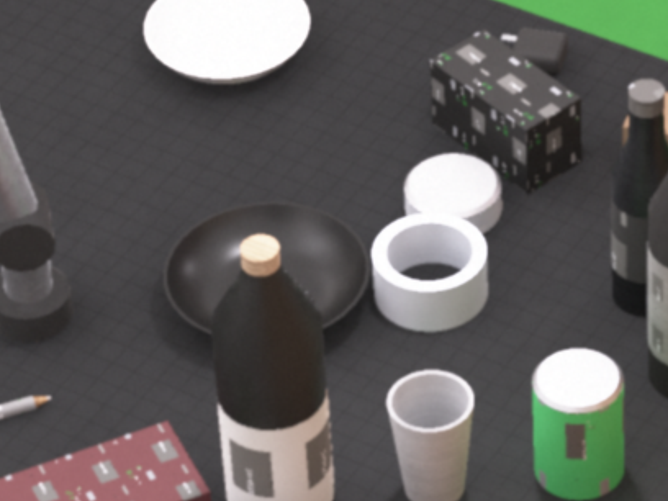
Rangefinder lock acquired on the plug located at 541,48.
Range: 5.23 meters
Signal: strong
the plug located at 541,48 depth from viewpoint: 5.23 meters.
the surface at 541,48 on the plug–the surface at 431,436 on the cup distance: 0.78 meters.
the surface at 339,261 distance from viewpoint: 4.98 meters.
